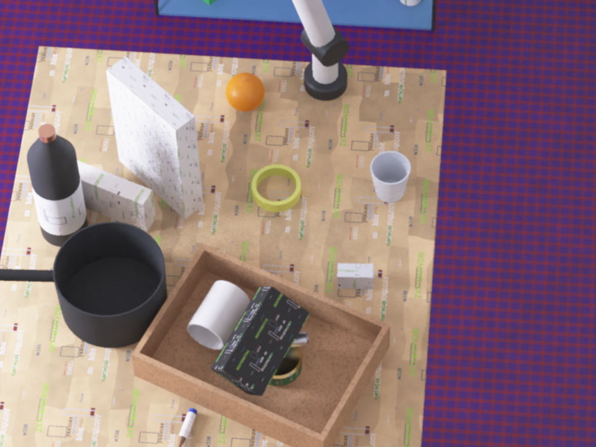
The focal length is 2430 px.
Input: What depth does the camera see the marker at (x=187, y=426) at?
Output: 14 feet.
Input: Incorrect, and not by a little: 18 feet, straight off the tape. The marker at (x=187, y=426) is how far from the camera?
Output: 18 feet.
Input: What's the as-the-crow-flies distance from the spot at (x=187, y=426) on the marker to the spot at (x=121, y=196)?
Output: 2 feet.
